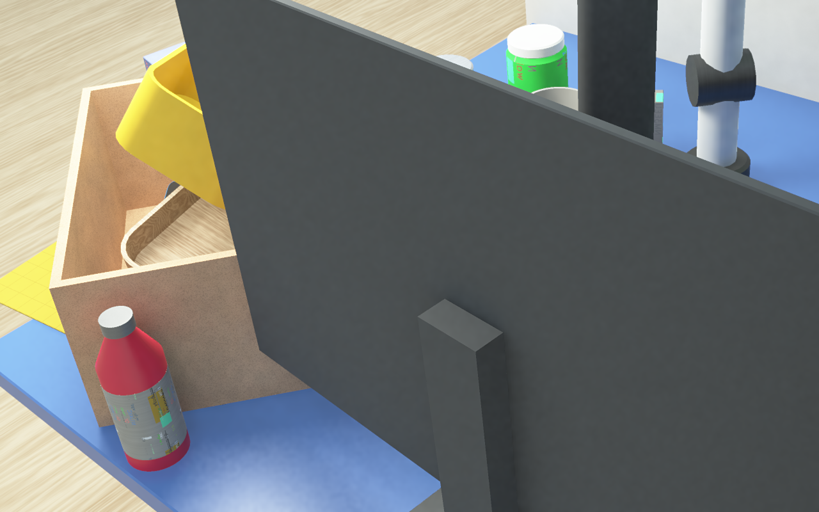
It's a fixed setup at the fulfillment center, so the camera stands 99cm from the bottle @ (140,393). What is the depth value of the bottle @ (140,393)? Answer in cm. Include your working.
Distance: about 99.0 cm, as given
So the depth is 99.0 cm.
